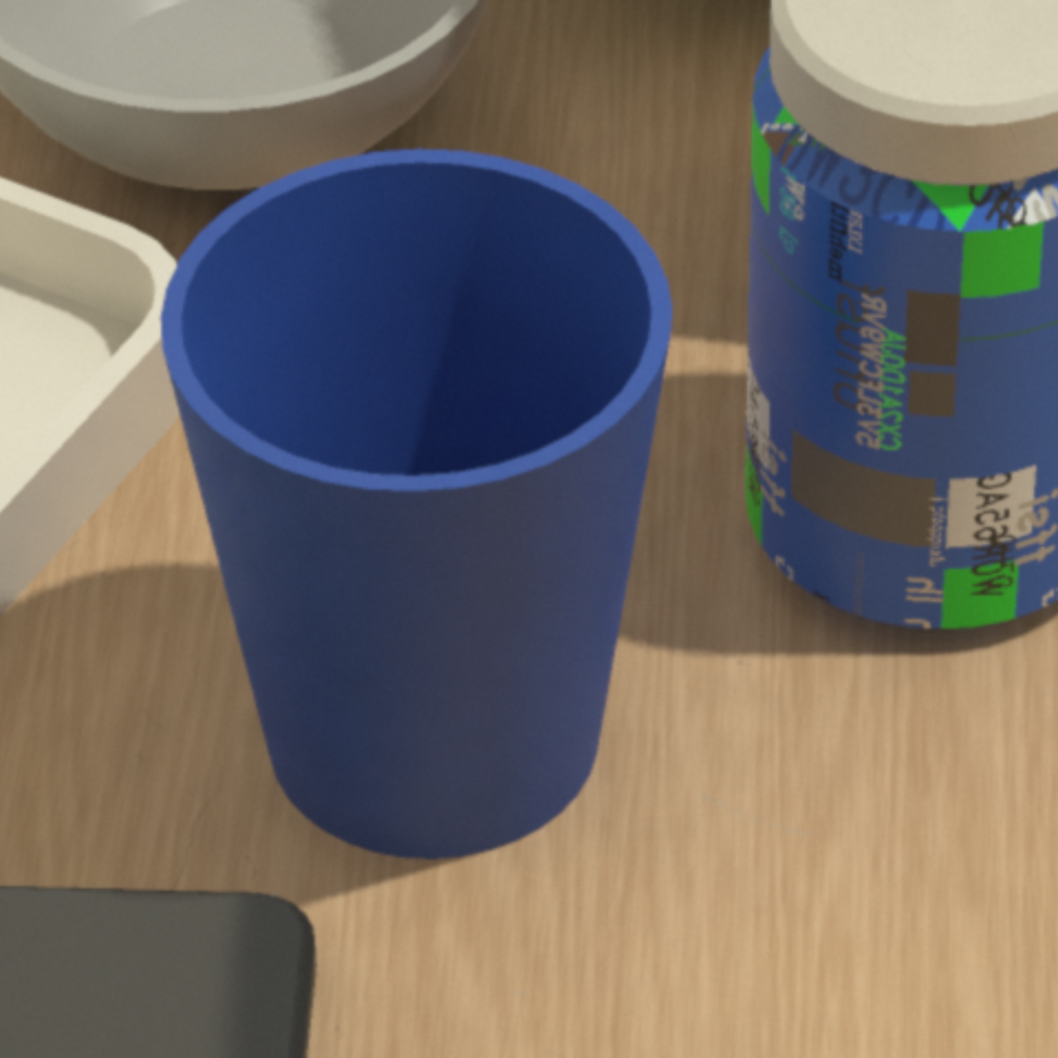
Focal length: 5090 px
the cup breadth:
0.066 m
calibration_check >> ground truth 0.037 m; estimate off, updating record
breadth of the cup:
0.037 m
